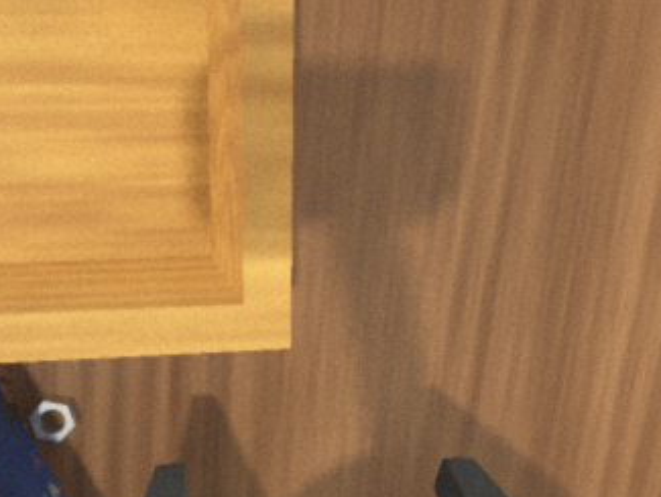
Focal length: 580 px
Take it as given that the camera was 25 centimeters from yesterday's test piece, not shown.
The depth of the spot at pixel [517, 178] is 16 centimeters.
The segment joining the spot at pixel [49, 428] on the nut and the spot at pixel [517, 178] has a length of 13 centimeters.
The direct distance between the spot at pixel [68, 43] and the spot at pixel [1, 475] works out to 9 centimeters.
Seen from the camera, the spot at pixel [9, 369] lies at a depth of 13 centimeters.
